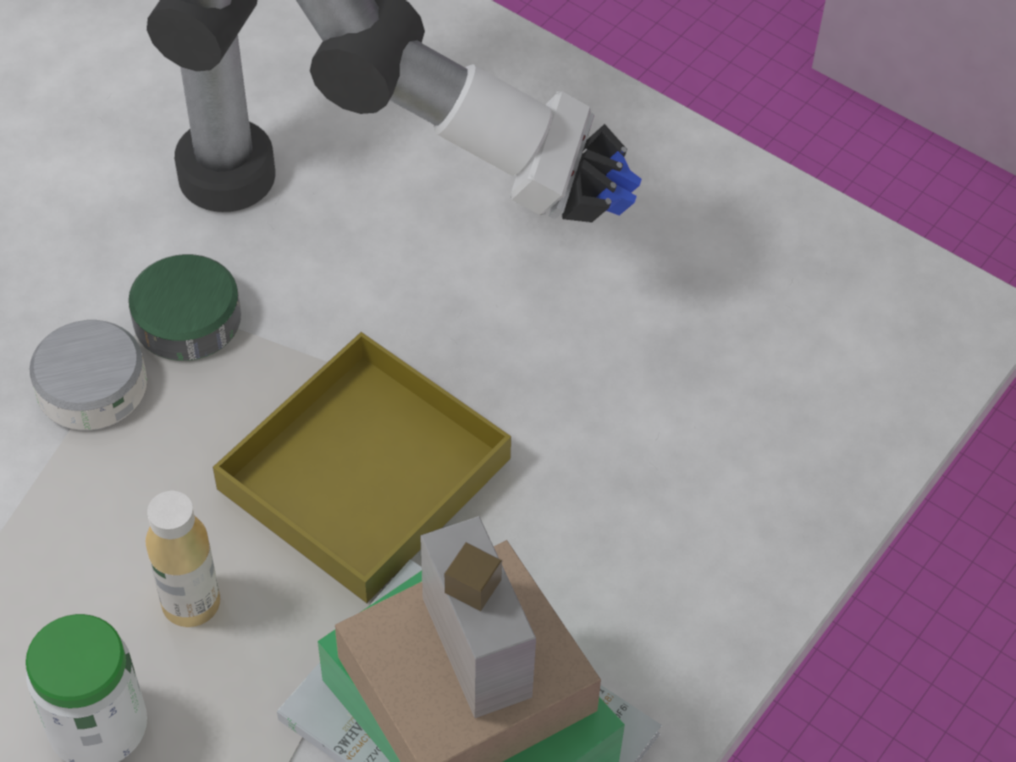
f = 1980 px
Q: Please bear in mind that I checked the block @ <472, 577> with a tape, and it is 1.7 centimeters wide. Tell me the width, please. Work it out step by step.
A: Actual size = 1.7 cm (your figure)
There's nothing to calculate: the width is 1.7 cm.
